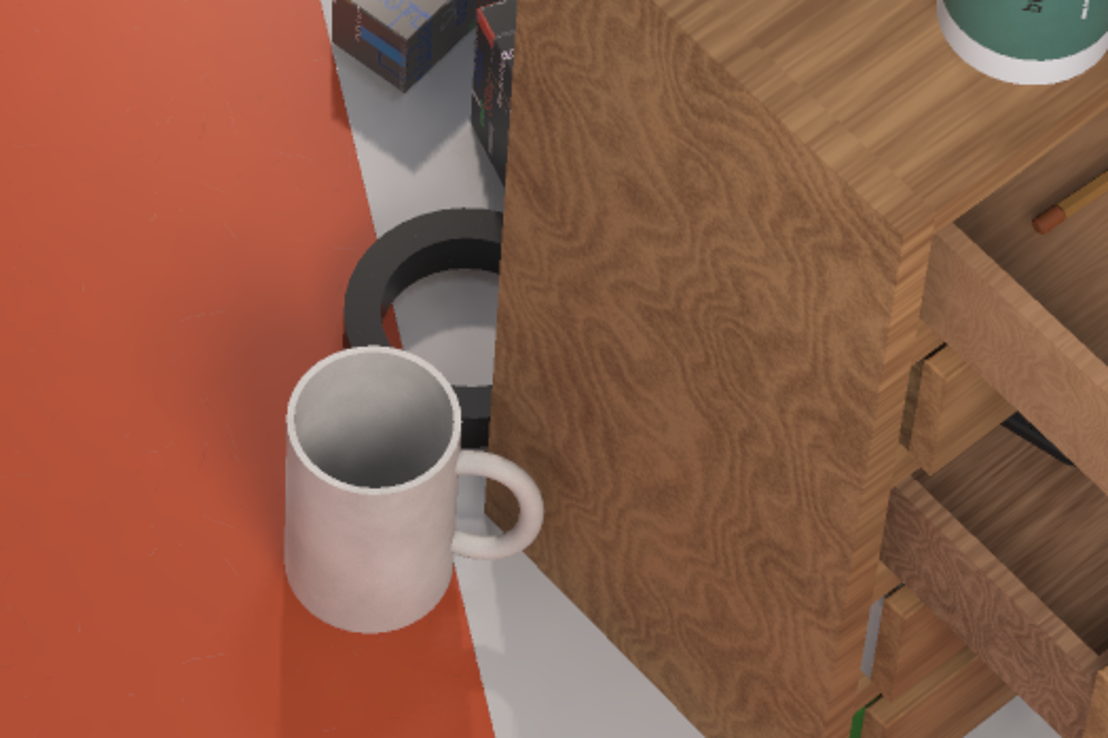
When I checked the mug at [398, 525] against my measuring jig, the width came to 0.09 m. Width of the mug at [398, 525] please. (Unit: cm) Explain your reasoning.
Physical size ≈ 9.0 cm (your figure)
There's nothing to calculate: the width is 9.0 cm.
